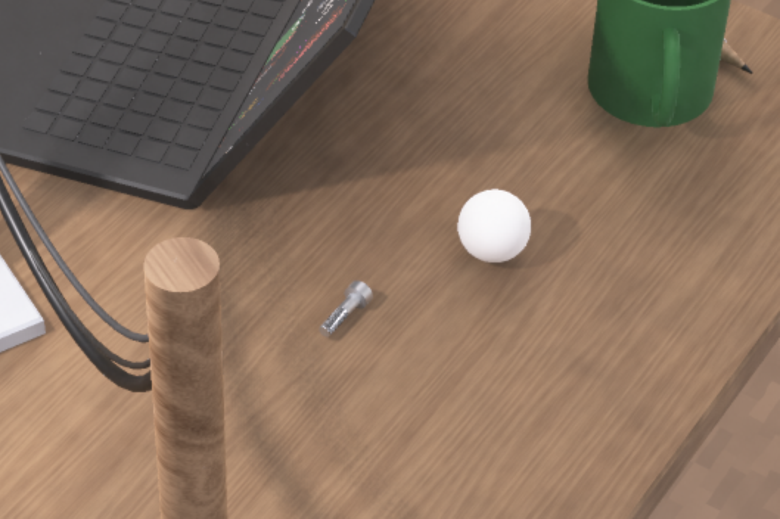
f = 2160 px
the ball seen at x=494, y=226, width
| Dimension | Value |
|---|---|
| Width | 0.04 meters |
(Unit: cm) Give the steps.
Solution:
Physical span = 4.0 cm (given)
Answer: 4.0 cm
